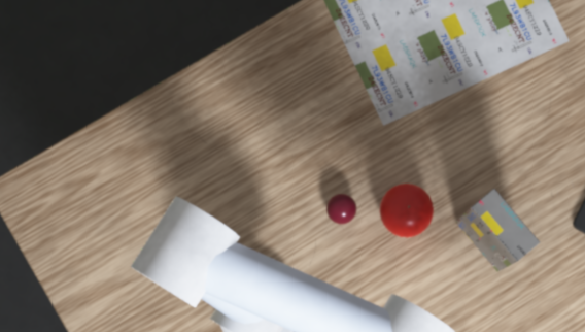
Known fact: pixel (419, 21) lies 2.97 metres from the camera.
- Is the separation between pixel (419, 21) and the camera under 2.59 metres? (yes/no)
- No
